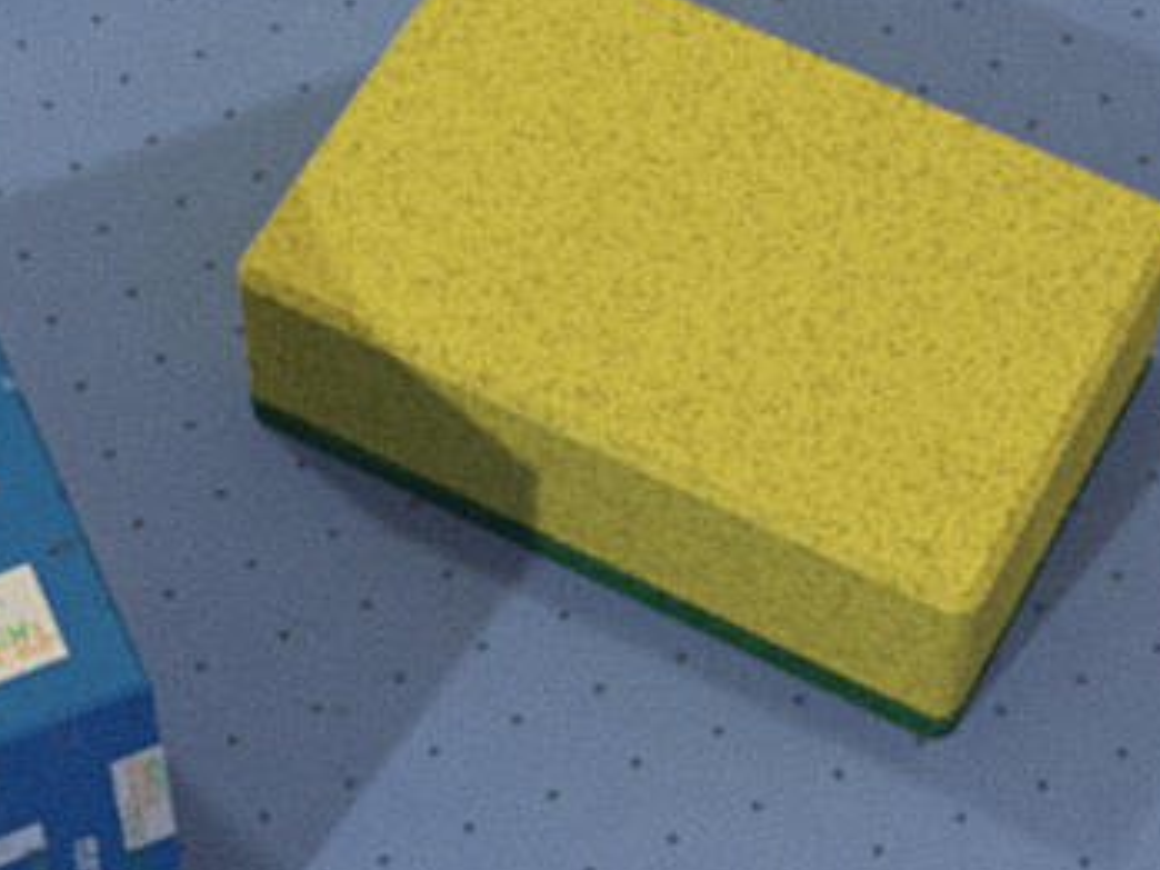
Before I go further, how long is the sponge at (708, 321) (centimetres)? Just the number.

11.5

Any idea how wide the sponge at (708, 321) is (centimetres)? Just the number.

8

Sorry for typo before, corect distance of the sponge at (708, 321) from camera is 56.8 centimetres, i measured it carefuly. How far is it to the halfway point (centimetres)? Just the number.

28.4

